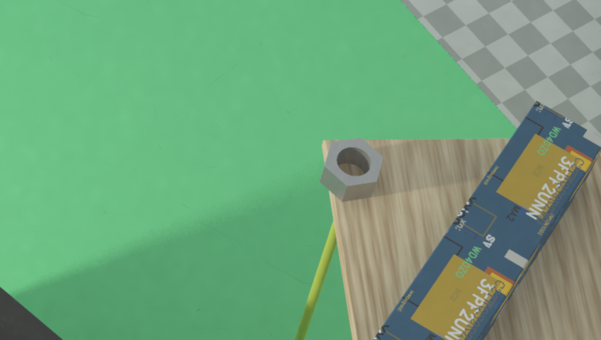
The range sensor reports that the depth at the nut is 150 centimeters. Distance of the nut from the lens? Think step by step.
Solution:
Distance from the camera ≈ 150.0 cm (as stated)
Answer: 150.0 cm
